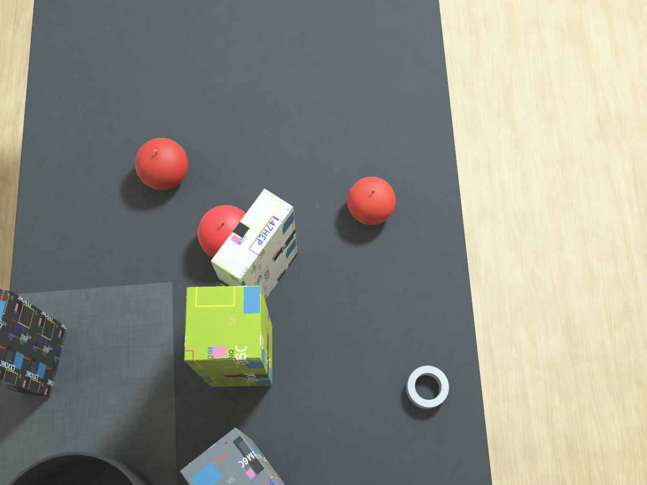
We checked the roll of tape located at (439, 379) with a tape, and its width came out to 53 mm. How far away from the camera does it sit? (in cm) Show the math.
Actual size = 5.3 cm (as stated)
Endpoints: (412, 372), (442, 401)
Size in the image = sqrt((442 - 412)^2 + (401 - 372)^2) = 42 px
Focal length: about 760 px
Depth = focal length * actual size / size in the image = 760 * 5.3 / 42 = 95.9 cm
